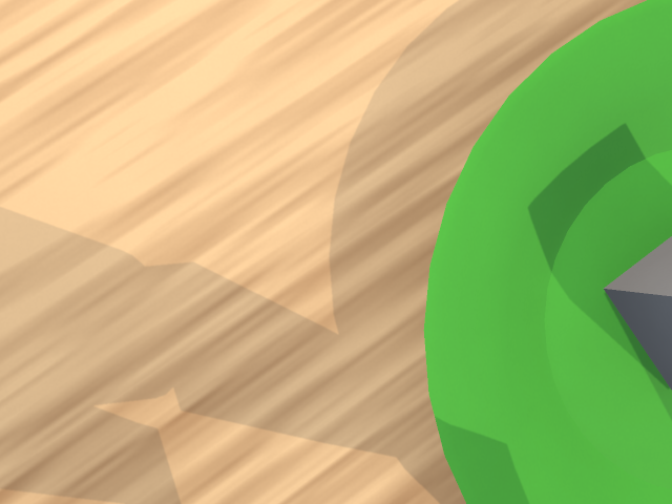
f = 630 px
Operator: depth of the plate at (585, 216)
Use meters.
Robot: 0.172
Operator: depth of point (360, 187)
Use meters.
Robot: 0.171
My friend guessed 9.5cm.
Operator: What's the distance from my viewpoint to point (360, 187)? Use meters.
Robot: 0.171
